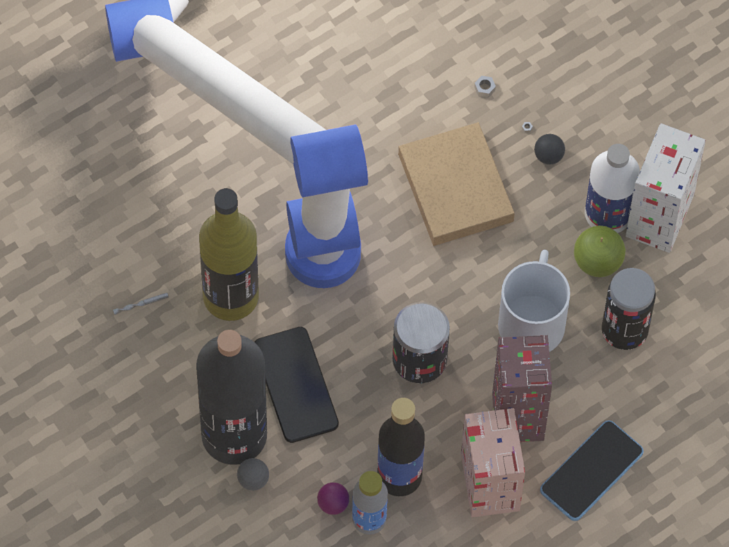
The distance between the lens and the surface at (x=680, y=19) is 5.23 metres.
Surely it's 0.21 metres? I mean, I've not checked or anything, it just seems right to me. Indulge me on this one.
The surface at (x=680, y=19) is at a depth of 5.23 metres.
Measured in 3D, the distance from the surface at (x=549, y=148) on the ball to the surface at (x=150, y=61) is 0.56 metres.
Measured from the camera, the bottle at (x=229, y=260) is 4.85 metres away.
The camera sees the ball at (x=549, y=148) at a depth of 5.1 metres.
